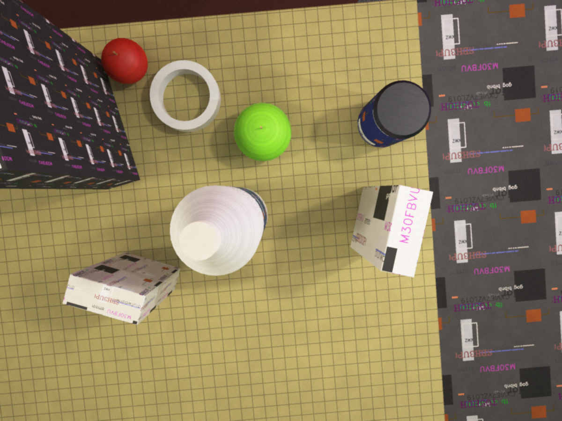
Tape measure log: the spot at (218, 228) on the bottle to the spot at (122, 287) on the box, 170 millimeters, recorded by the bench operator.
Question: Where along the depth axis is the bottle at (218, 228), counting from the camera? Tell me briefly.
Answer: Depth: 260 millimeters.

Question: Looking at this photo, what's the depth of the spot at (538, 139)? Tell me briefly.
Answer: The camera is 1087 millimeters from the spot at (538, 139).

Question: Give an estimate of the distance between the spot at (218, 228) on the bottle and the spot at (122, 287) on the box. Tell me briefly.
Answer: According to the information above, 170 millimeters.

